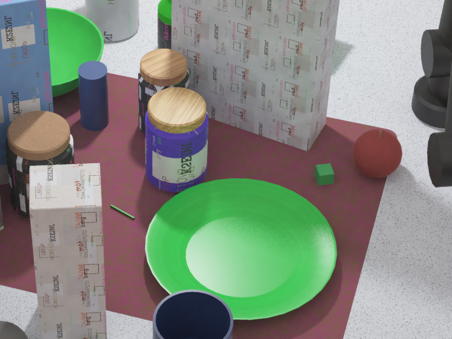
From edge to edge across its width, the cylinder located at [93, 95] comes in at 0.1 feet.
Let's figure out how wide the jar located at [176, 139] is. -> 0.2 feet
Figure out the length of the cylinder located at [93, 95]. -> 0.3 feet
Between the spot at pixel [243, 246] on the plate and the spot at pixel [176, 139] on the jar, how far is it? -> 0.4 feet
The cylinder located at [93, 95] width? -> 0.1 feet
